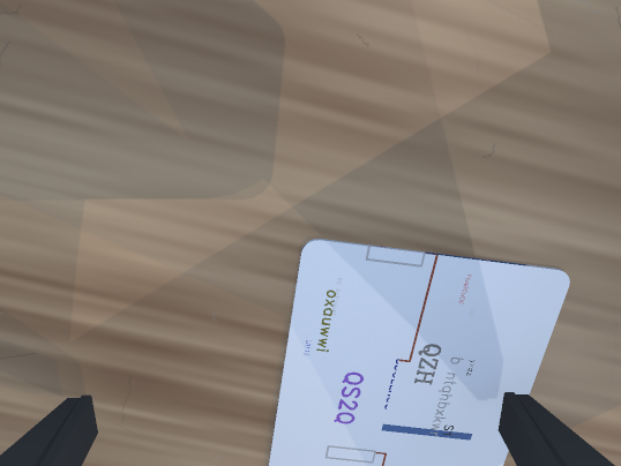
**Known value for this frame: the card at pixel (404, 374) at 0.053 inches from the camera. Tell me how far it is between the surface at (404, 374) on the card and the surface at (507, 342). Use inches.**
1 inch

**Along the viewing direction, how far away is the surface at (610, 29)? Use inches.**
3 inches

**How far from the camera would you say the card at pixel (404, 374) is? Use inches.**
It looks closer to 4 inches, so I'd double-check that 0.053 inches.

